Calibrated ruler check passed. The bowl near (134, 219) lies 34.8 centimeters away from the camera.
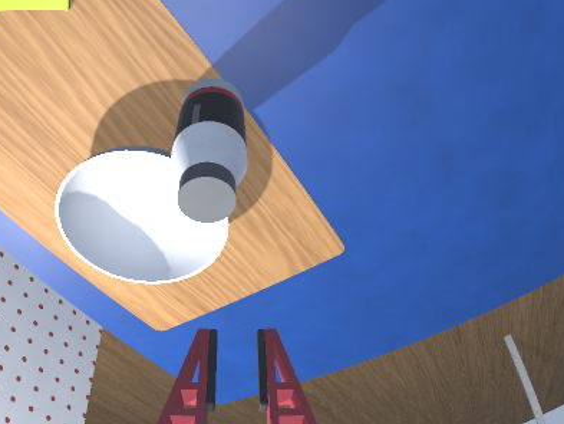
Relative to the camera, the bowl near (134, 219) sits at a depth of 34.8 centimeters.
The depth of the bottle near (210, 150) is 21.8 centimeters.
